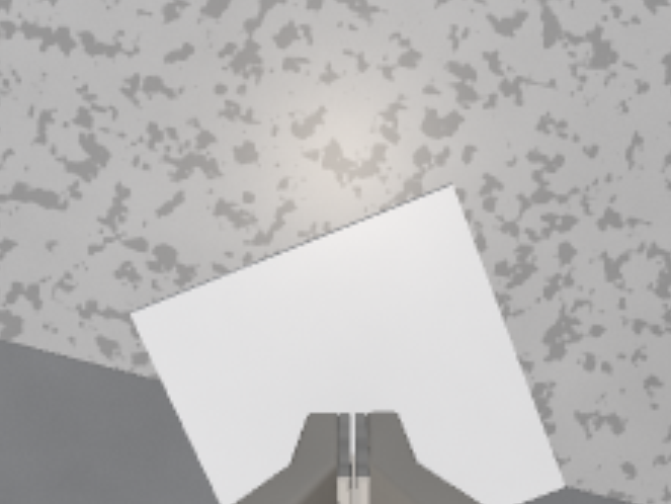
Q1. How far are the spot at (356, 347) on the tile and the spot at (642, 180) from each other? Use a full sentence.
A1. As the crow flies, the spot at (356, 347) on the tile to the spot at (642, 180) is 0.079 m.

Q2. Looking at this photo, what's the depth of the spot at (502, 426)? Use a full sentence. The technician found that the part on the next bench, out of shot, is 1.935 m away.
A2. Along the camera's viewing axis, the spot at (502, 426) is 0.184 m out.

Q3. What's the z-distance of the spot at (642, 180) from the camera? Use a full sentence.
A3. The spot at (642, 180) sits 0.176 m from the camera.

